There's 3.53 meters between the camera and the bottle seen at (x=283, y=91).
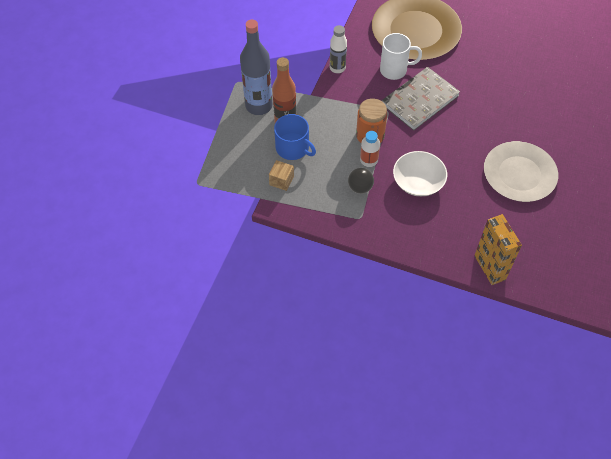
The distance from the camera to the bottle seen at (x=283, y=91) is 3.53 meters.
